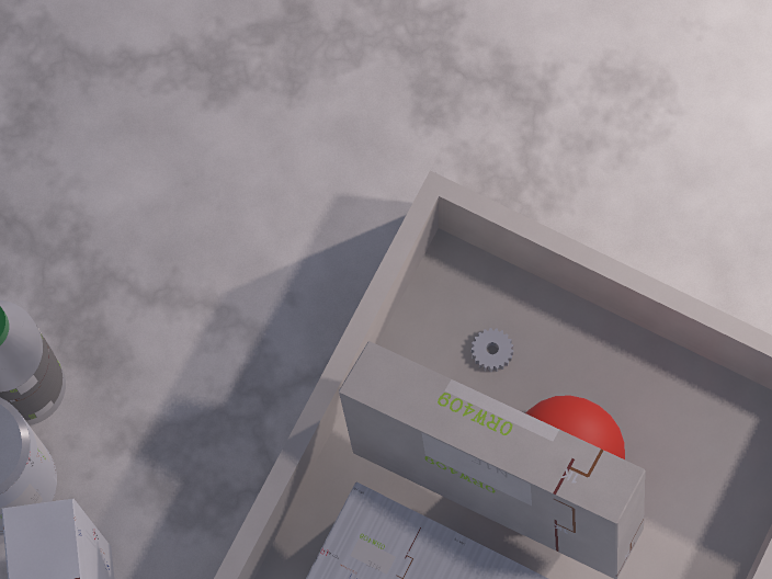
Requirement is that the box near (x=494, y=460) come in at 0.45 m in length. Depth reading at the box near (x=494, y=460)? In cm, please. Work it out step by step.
True size ≈ 19.4 cm
Edges: (342, 385), (641, 530)
Size in pixels = √((641 - 342)² + (530 - 385)²) = 332 px
Focal length ≈ 2490 px
Depth = focal length × true size / size in pixels = 2490 × 19.4 / 332 = 145.5 cm
